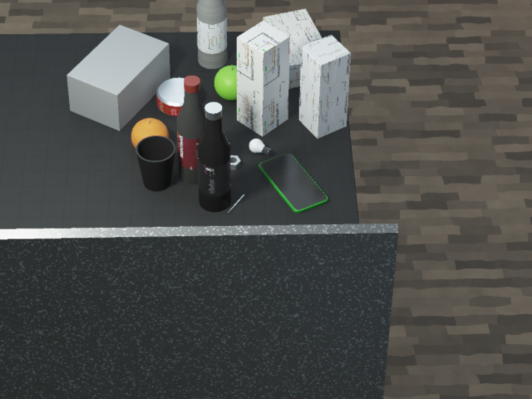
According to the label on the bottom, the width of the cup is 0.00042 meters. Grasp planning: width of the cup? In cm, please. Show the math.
0.00042 meters can't be right, so I'll go by the picture.
Depth ≈ 310.7 cm
Edge pixels: (139, 163), (173, 163)
Size in pixels = 173 − 139 = 34 px
Focal length ≈ 1680 px
Real size = depth × size in pixels ÷ focal length = 310.7 × 34 ÷ 1680 = 6.3 cm
